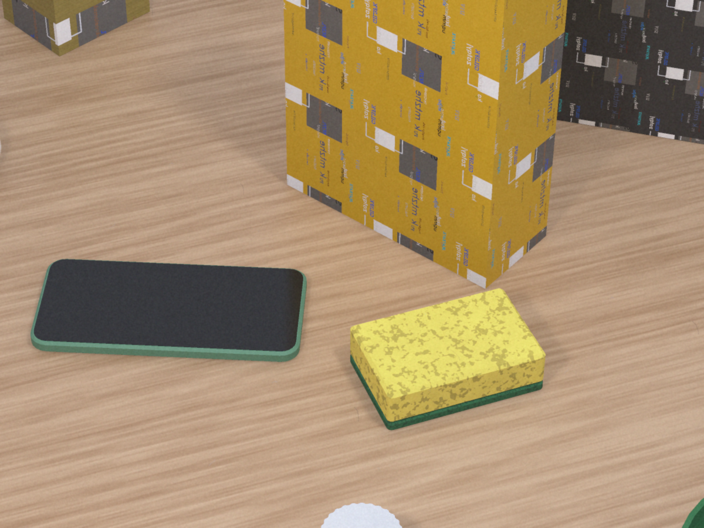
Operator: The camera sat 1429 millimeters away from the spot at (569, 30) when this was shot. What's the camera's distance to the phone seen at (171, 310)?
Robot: 1312 millimeters.
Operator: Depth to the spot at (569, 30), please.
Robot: 1429 millimeters.
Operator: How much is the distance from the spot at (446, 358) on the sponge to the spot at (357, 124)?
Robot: 185 millimeters.
